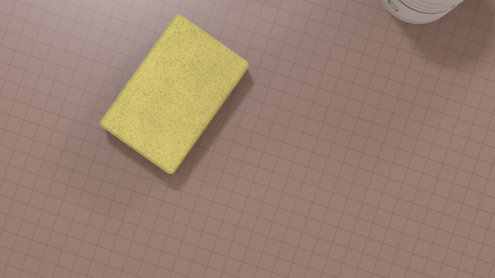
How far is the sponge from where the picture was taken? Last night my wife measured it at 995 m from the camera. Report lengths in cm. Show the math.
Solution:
995 m can't be right, so I'll go by the picture.
Actual span ≈ 6.9 cm
Opposite edges: (138, 68), (211, 120)
Span in the image = √((211 - 138)² + (120 - 68)²) = 90 px
Focal length ≈ 1290 px
Distance = focal length × actual span / span in the image = 1290 × 6.9 / 90 = 98.9 cm
